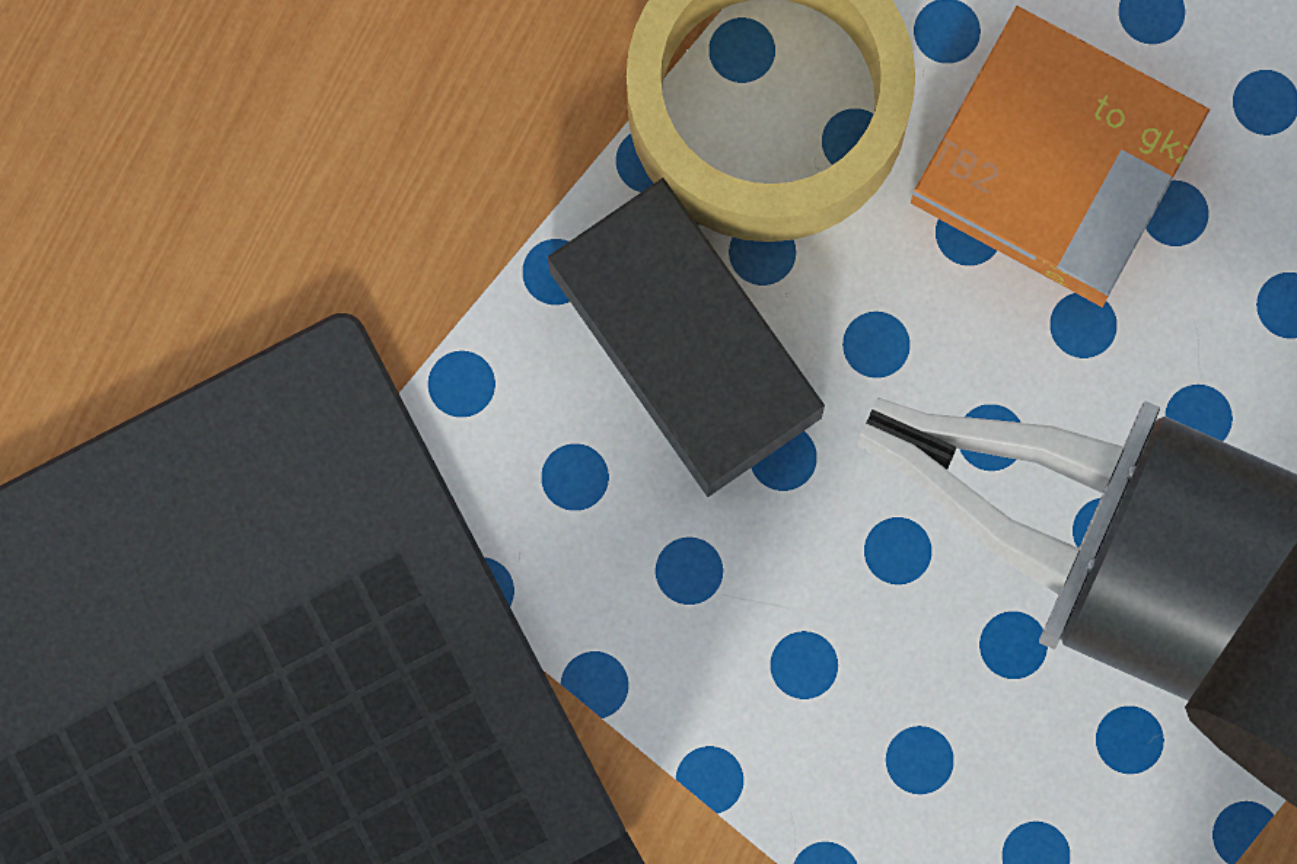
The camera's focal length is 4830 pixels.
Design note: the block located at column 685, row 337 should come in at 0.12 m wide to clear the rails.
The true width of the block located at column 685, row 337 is 0.05 m.
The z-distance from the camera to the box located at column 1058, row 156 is 1.68 m.
